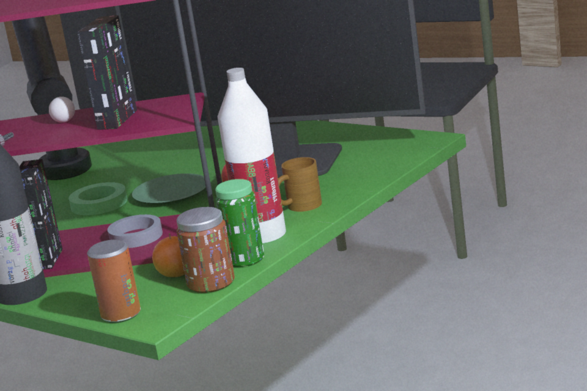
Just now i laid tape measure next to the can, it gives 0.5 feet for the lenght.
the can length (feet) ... 0.5
